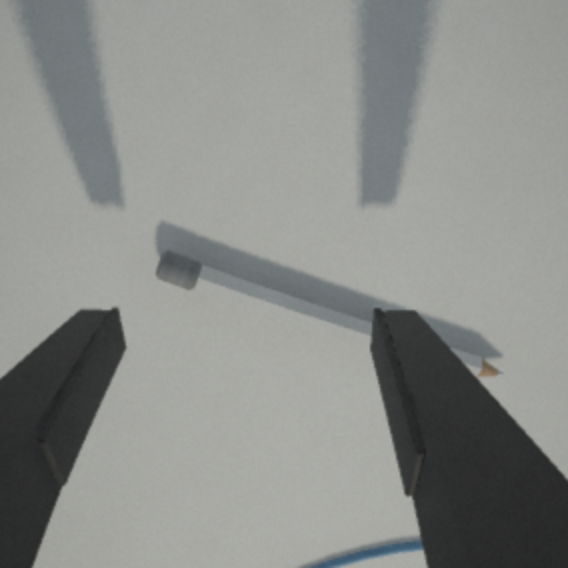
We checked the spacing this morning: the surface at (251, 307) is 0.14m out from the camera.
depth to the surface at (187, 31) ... 0.11m
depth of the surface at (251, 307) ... 0.14m
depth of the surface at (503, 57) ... 0.111m
